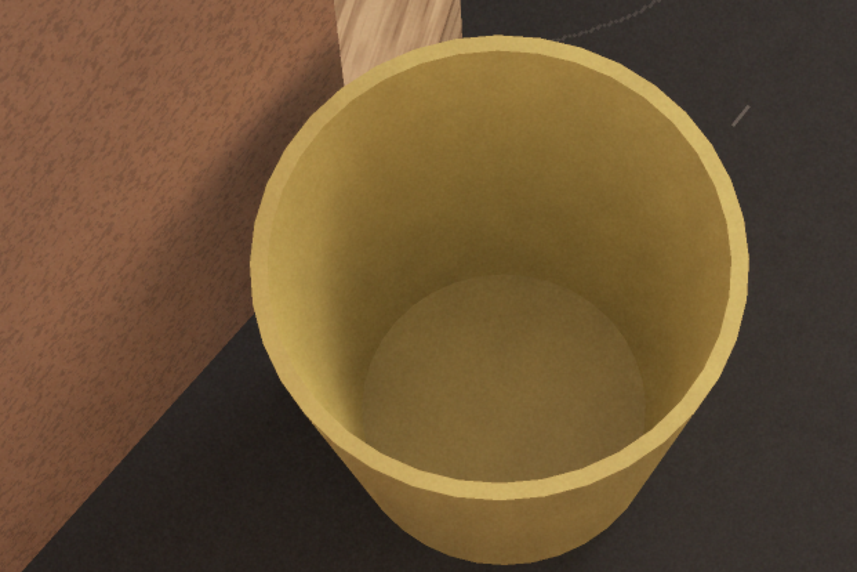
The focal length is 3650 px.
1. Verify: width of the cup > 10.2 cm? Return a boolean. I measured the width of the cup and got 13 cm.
True
